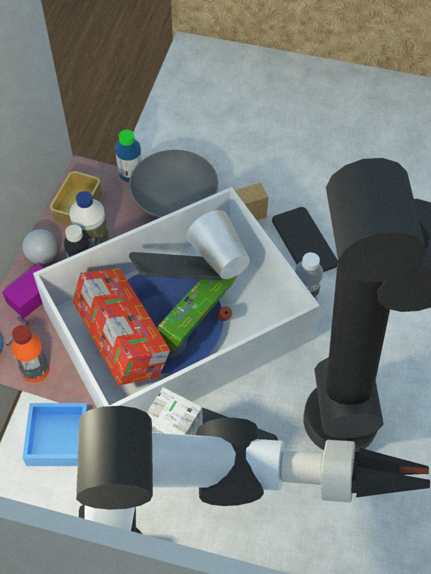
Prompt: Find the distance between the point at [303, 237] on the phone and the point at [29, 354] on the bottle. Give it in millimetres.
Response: It's about 584 mm.

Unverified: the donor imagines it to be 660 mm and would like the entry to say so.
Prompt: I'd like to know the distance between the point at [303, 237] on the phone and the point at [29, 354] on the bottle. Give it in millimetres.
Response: Approximately 584 mm.

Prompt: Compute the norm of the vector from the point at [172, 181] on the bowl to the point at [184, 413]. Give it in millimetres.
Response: Looks like 636 mm.

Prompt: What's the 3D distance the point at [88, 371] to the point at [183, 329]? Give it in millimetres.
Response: Just about 179 mm.

